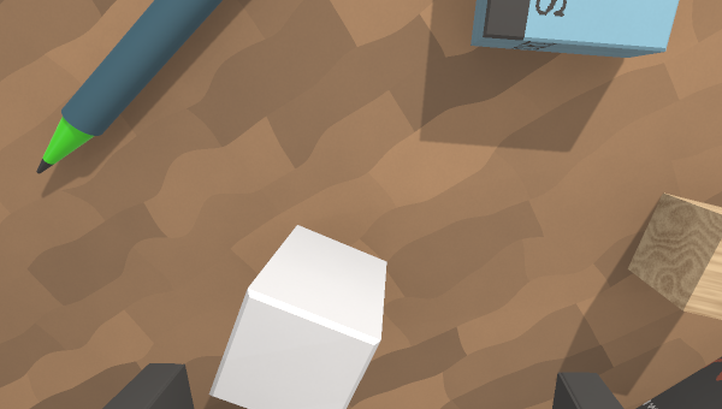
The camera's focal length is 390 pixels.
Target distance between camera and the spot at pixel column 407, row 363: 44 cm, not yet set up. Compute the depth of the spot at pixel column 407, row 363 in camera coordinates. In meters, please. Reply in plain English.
Seen from the camera, the spot at pixel column 407, row 363 lies at a depth of 0.159 metres.
